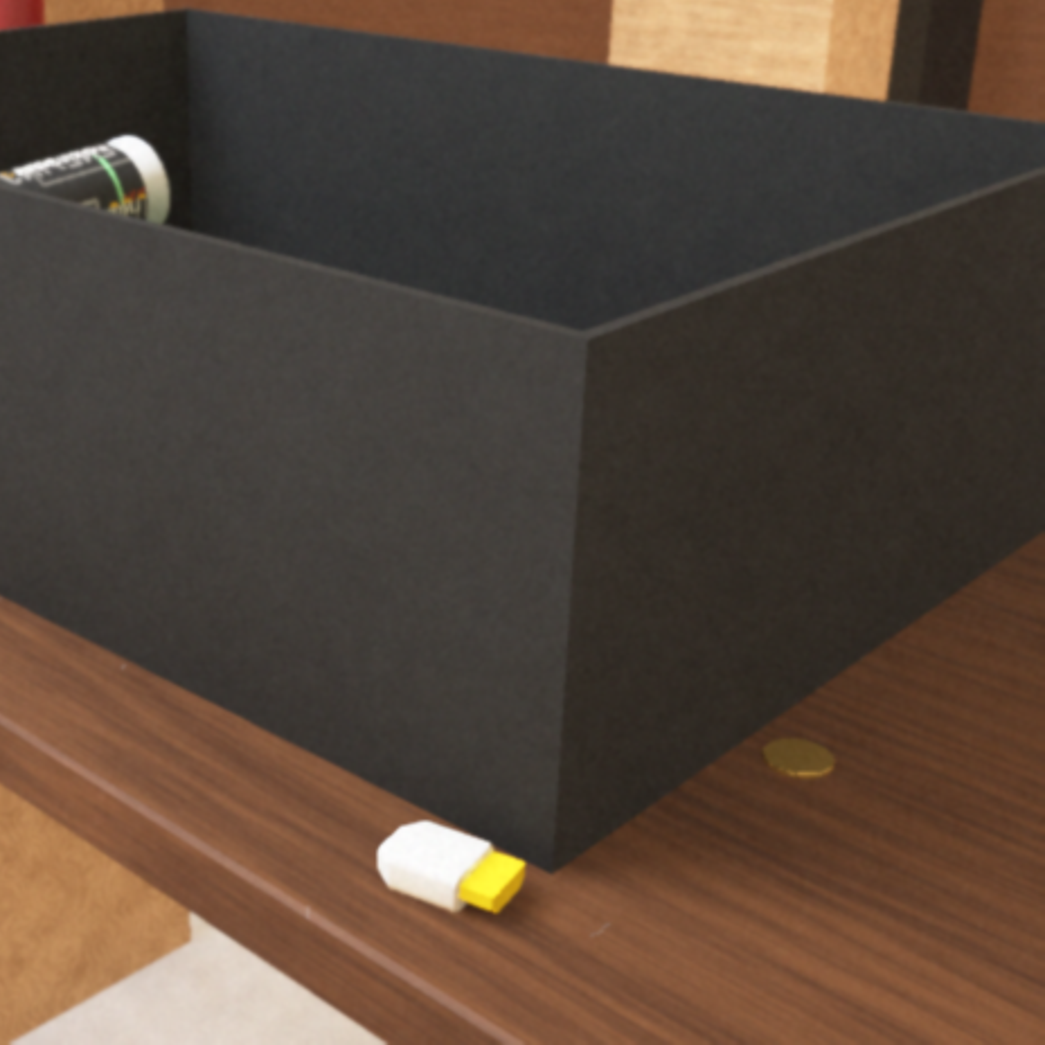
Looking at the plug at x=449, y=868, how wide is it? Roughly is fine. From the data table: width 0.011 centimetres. I think there's been a mix-up: it looks like 2 centimetres, not 0.011 centimetres.
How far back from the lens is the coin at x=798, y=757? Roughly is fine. It's 59 centimetres away.
